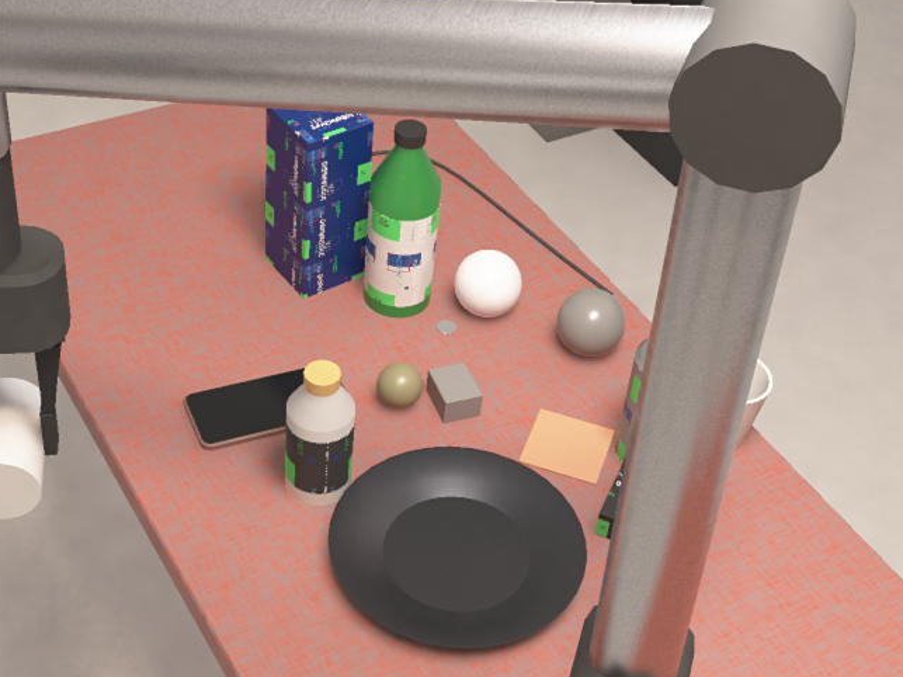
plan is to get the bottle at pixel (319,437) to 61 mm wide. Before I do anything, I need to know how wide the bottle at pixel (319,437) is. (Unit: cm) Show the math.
Distance from the camera ≈ 127.0 cm
Edge pixels: (285, 431), (353, 434)
Size in pixels = √((353 - 285)² + (434 - 431)²) = 68 px
Focal length ≈ 1530 px
Actual size = distance from the camera · size in pixels / focal length = 127.0 · 68 / 1530 = 5.6 cm
